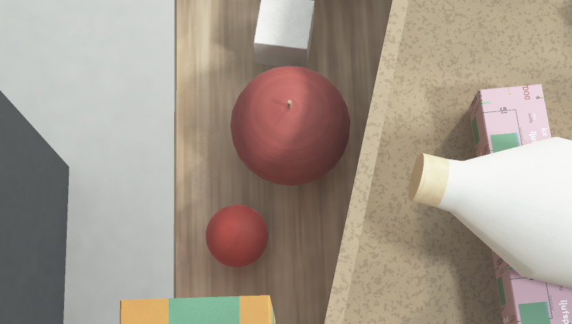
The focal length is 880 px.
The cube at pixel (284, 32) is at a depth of 24.7 inches.
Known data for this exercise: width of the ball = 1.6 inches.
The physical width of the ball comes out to 1.6 inches.
